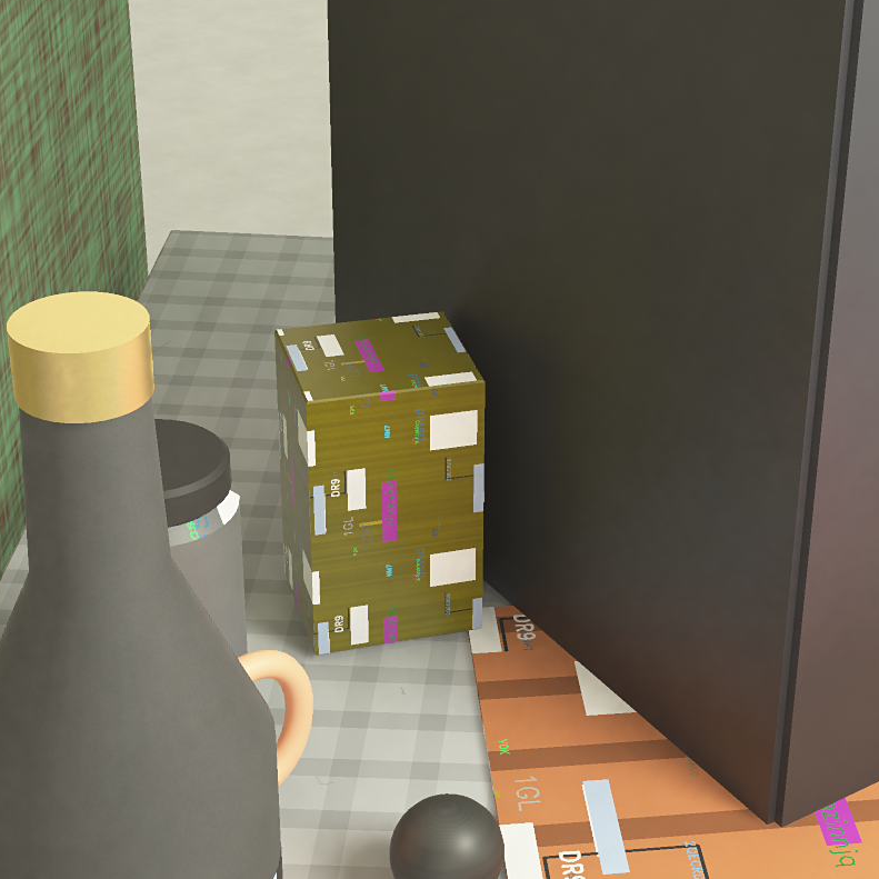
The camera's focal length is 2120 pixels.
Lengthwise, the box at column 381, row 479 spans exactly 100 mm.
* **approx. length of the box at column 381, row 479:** 100 mm
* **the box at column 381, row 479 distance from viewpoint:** 628 mm
